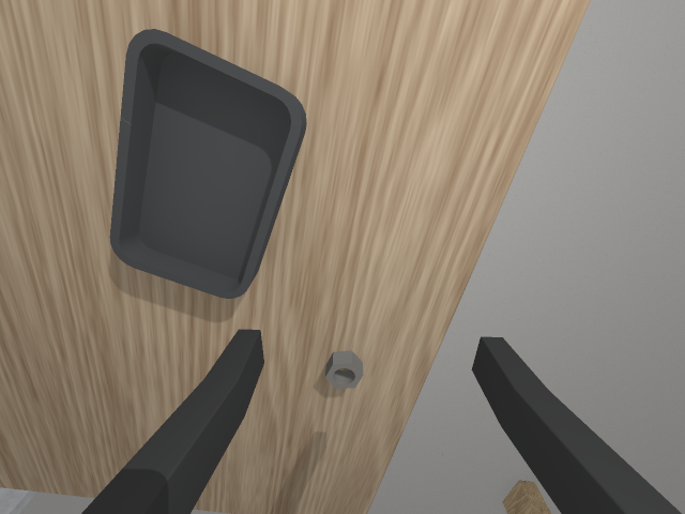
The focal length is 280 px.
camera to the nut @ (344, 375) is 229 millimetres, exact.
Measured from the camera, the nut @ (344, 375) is 229 millimetres away.
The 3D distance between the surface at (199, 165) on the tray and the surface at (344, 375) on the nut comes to 182 millimetres.
